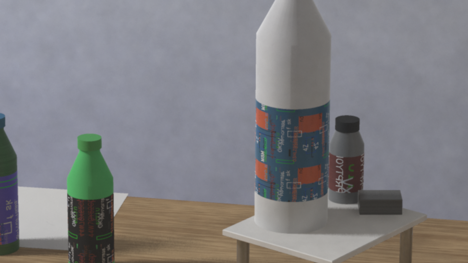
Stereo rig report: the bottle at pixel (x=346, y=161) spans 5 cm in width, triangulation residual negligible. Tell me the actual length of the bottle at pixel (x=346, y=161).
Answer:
13 cm
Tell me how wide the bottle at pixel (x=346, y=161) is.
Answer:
5 cm
